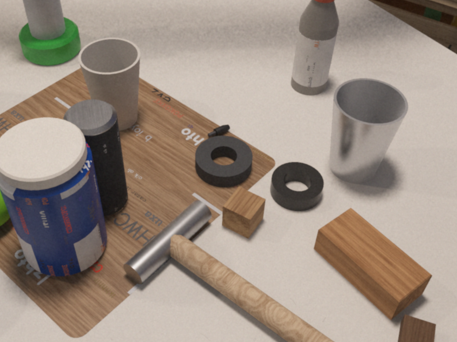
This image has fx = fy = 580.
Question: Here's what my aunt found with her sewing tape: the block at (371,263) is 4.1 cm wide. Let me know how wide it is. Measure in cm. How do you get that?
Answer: True size = 4.1 cm, as given
No estimate is needed, so the answer is 4.1 cm.
